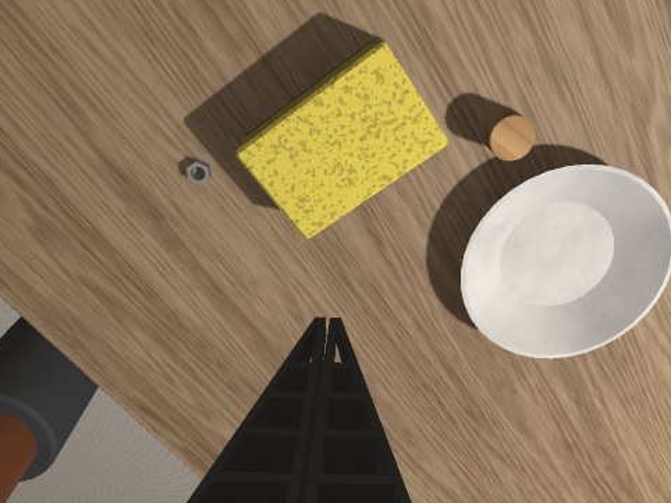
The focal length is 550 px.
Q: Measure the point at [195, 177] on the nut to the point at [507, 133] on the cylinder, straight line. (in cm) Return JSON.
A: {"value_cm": 19}
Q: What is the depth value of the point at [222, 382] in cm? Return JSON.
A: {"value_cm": 41.9}
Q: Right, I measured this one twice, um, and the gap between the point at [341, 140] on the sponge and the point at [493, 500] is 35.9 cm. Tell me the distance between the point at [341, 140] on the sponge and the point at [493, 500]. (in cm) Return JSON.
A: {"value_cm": 35.9}
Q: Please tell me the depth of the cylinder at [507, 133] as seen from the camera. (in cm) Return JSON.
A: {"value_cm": 31}
